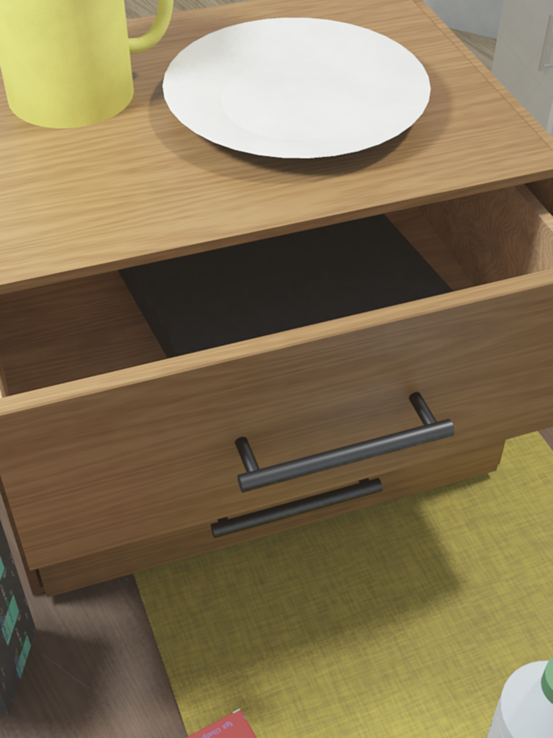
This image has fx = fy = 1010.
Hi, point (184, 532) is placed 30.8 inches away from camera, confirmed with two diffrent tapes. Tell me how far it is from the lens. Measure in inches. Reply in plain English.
The z-distance from the camera to point (184, 532) is 30.8 inches.
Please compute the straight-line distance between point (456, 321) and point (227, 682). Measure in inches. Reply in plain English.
As the crow flies, point (456, 321) to point (227, 682) is 13 inches.
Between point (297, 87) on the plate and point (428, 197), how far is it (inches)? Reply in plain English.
In the real scene, point (297, 87) on the plate and point (428, 197) are separated by 5.7 inches, point to point.
